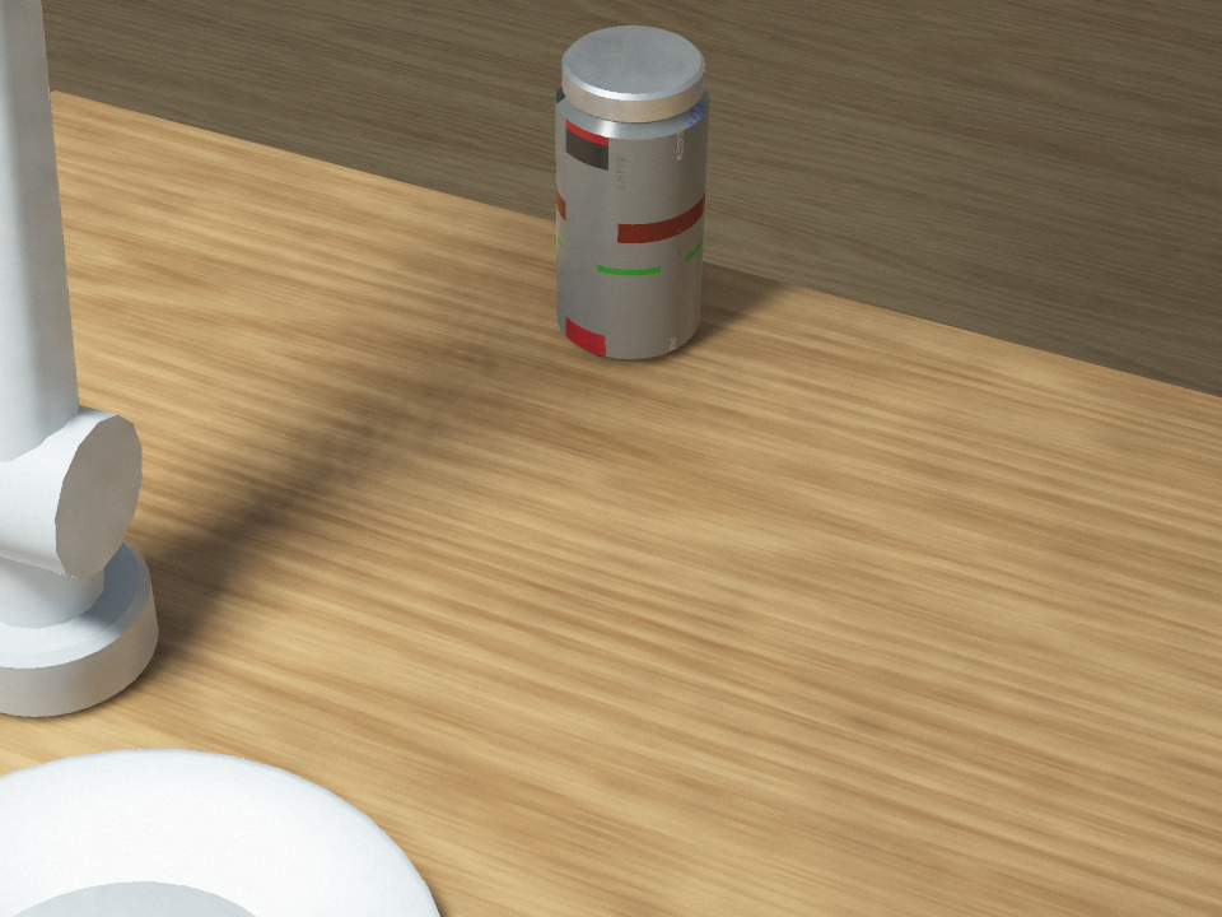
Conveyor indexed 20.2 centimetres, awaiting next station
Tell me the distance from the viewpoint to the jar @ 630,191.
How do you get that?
Physical span: about 6.7 cm
Opposite edges: (556, 193), (704, 193)
Apparent span = 704 - 556 = 148 px
Focal length: about 2270 px
Depth = focal length * physical span / apparent span = 2270 * 6.7 / 148 = 102.8 cm
